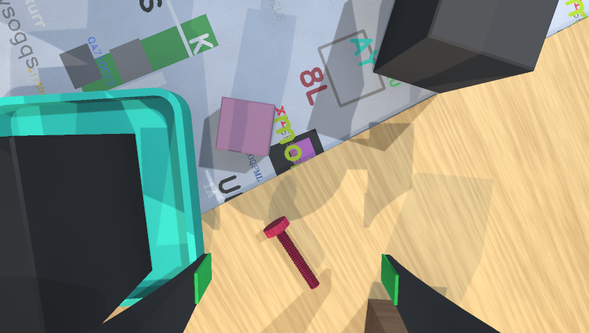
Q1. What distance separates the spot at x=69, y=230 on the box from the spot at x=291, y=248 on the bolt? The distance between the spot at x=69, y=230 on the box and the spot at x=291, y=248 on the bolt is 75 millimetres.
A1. 75 millimetres

